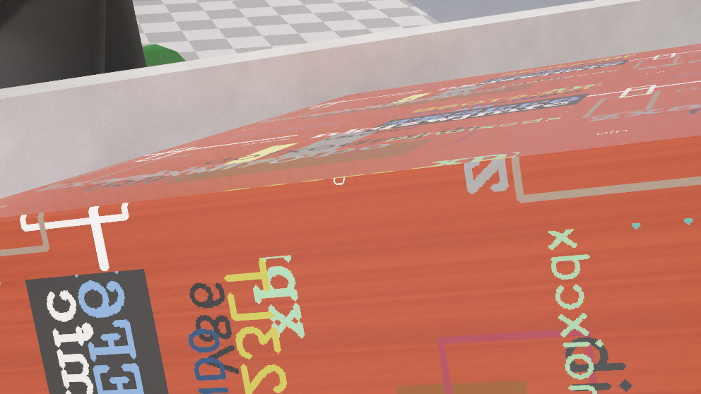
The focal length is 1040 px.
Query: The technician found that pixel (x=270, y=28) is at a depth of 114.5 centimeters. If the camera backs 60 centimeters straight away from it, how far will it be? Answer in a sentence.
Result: It works out to 174.5 centimeters.
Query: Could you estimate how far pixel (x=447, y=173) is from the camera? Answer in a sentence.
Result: The z-distance from the camera to pixel (x=447, y=173) is 15.9 centimeters.
